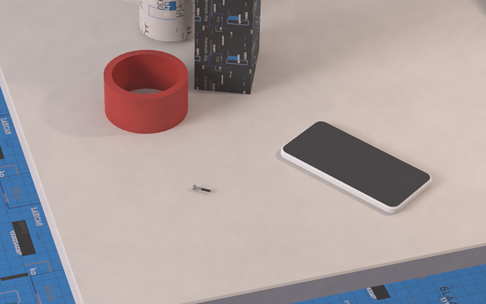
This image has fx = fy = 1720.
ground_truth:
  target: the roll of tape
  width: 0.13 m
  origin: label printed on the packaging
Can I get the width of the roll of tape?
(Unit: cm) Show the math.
Real size = 13.0 cm, as given
No estimate is needed, so the answer is 13.0 cm.
